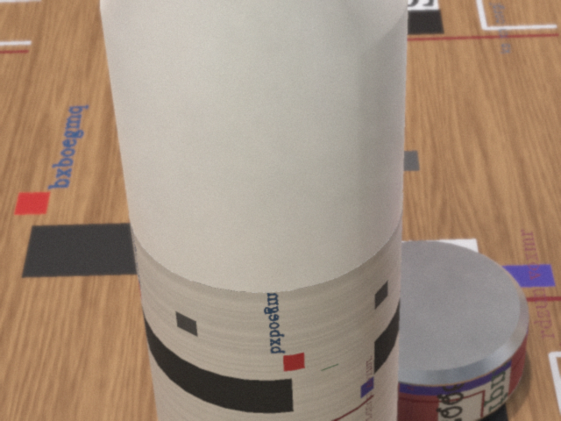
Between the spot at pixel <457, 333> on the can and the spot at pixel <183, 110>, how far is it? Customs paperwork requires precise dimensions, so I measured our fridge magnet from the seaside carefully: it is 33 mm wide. Around 226 mm
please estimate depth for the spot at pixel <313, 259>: Around 406 mm
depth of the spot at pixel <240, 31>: Around 358 mm
